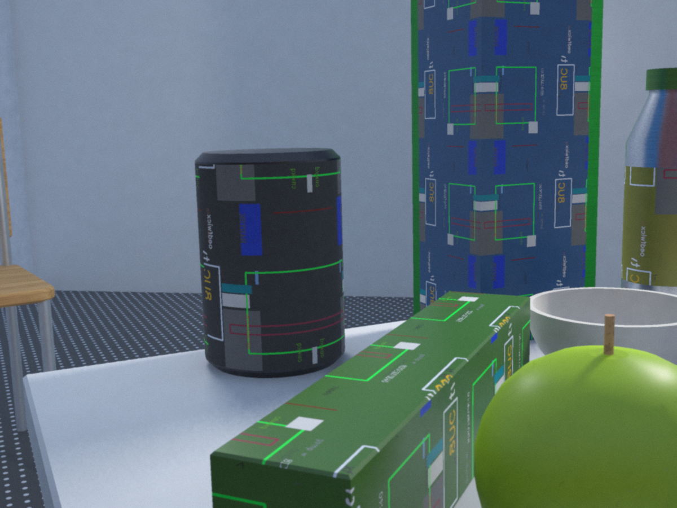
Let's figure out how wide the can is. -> 7.1 cm
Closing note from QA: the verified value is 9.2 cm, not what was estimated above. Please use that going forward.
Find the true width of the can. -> 9.2 cm
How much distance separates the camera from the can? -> 49.4 cm
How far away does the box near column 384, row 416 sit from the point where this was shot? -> 27.9 cm
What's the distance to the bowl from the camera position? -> 53.6 cm
